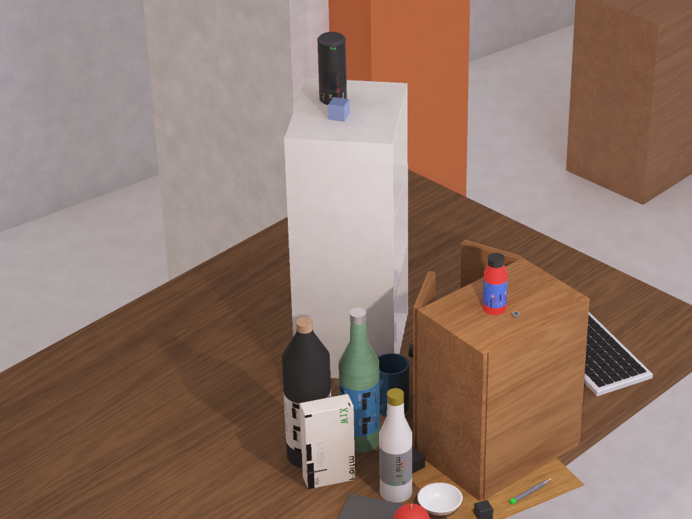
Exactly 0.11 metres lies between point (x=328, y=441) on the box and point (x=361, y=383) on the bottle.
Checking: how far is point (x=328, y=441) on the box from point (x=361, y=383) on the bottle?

0.11 metres.

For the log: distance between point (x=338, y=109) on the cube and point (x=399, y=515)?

0.66 metres.

